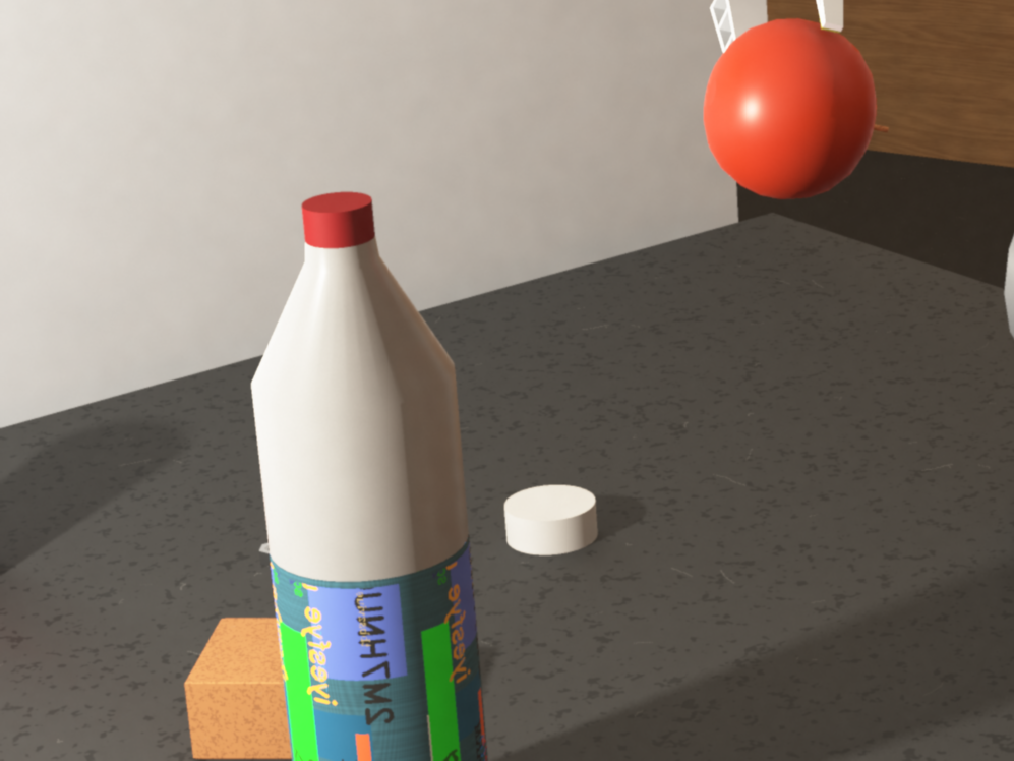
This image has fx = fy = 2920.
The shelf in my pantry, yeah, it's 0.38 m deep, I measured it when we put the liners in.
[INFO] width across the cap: 0.05 m
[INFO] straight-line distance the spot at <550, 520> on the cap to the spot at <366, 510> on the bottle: 0.41 m
